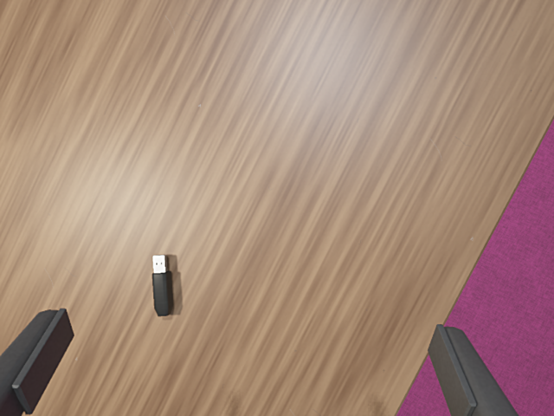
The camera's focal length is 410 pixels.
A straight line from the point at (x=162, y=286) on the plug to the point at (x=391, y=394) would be 173mm long.
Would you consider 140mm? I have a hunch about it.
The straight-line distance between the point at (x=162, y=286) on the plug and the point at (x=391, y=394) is 173mm.
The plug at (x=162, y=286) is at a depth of 286mm.
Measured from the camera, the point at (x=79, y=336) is 307mm away.
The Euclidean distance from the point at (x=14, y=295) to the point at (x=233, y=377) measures 179mm.
